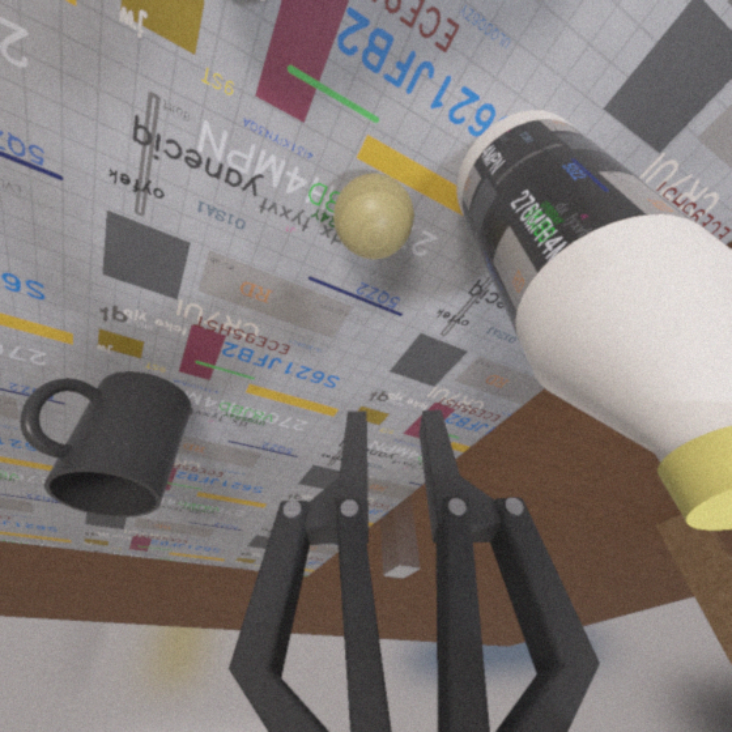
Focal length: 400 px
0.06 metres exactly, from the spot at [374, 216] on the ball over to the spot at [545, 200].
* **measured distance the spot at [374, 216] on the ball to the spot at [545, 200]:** 0.06 metres
